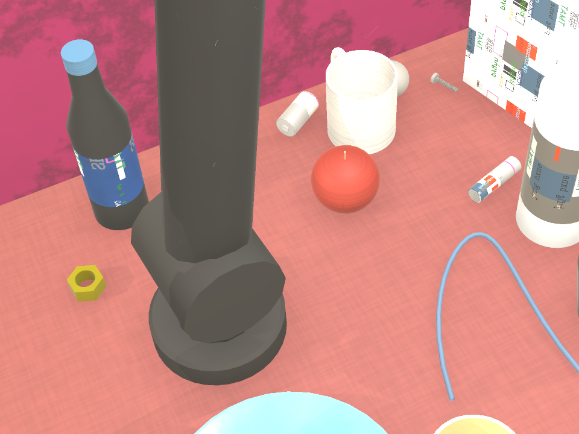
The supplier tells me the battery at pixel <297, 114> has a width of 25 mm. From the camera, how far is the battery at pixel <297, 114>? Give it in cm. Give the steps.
Real size ≈ 2.5 cm, as given
Edge pixels: (289, 106), (306, 121)
Apparent size = sqrt((306 - 289)^2 + (121 - 106)^2) = 23 px
Focal length ≈ 1070 px
Depth = focal length * real size / apparent size = 1070 * 2.5 / 23 = 116.3 cm
